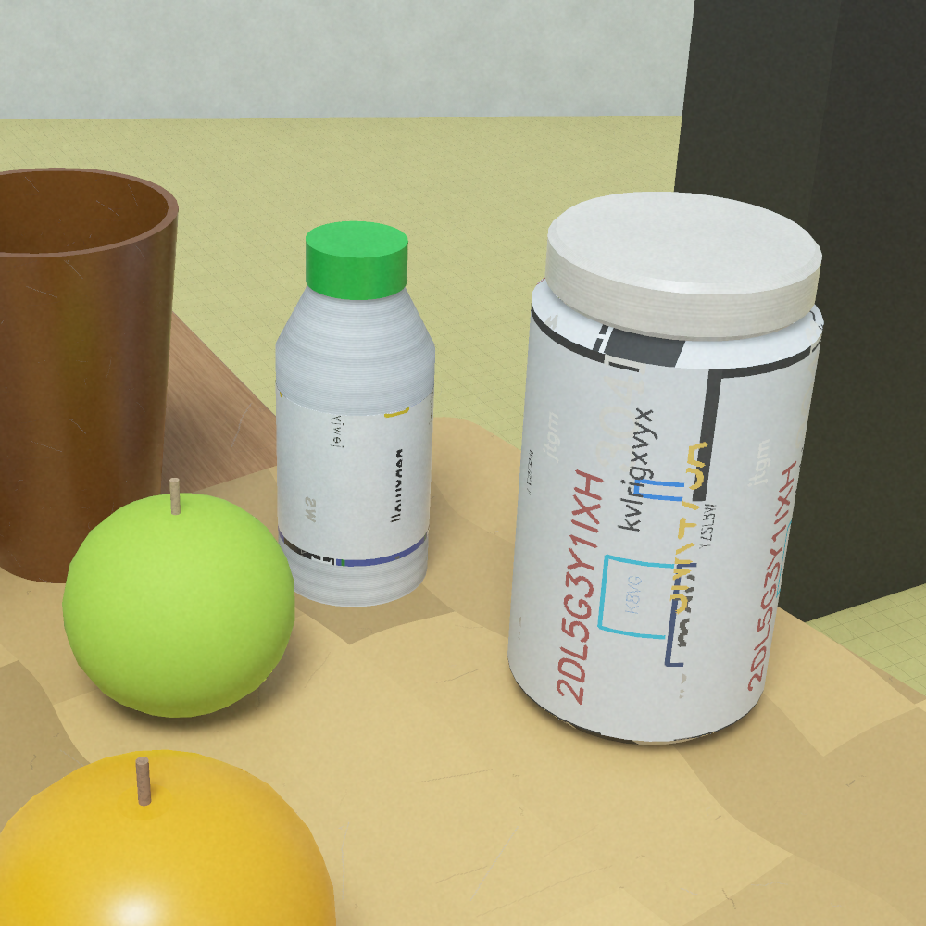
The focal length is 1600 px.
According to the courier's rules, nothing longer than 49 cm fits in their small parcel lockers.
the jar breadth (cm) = 7.3
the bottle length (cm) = 11.9
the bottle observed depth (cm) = 46.9
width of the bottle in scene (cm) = 4.7
